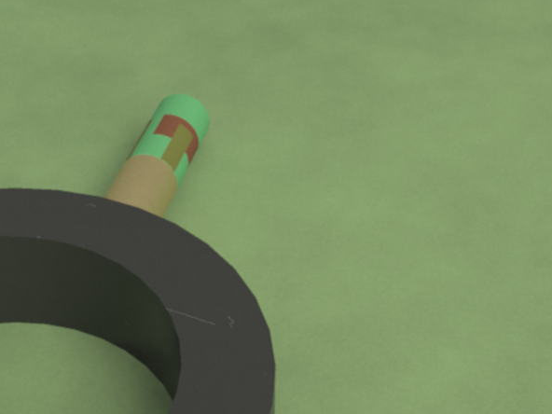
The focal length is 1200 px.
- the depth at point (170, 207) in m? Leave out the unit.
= 0.291
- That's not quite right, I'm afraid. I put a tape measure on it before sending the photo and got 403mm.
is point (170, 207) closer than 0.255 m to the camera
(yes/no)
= No.
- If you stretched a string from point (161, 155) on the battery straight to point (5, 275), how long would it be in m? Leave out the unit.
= 0.075
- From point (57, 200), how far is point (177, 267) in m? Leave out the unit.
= 0.048
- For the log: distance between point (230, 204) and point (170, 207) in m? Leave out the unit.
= 0.021
